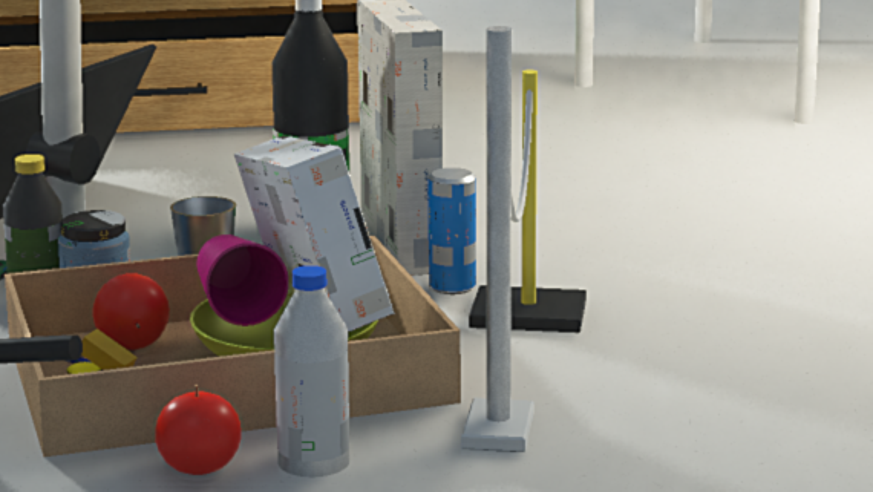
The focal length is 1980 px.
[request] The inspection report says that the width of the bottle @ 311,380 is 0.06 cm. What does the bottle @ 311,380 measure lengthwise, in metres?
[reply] about 0.19 m
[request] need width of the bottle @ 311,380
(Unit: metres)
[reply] That 0.06 cm doesn't fit this picture. I'd estimate 0.06 m.
